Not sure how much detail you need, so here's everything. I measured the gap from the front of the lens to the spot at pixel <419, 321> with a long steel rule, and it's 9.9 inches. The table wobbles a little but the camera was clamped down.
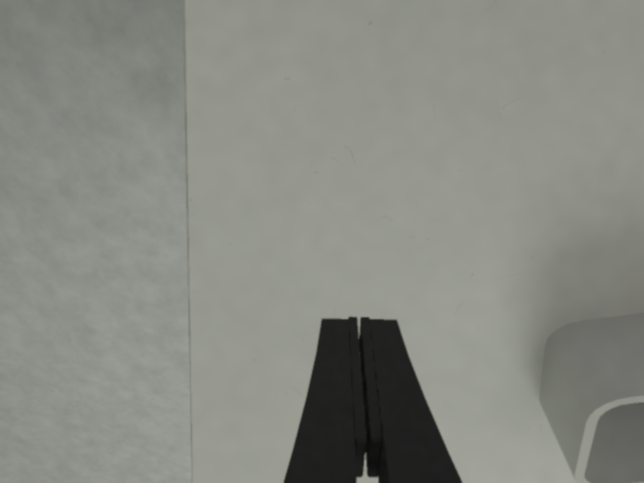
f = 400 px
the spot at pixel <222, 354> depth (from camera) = 10.9 inches
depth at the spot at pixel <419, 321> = 9.9 inches
